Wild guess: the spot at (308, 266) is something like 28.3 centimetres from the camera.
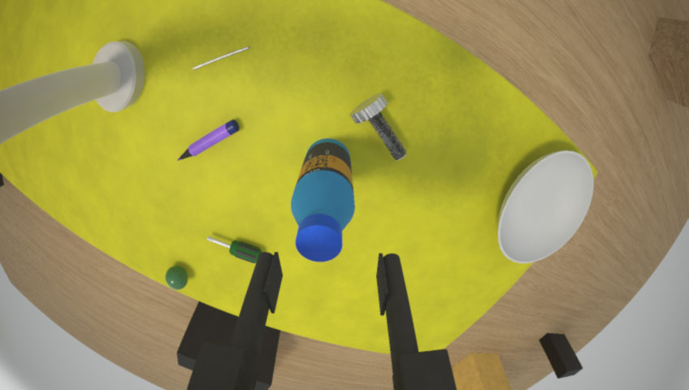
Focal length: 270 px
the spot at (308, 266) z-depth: 37.7 centimetres
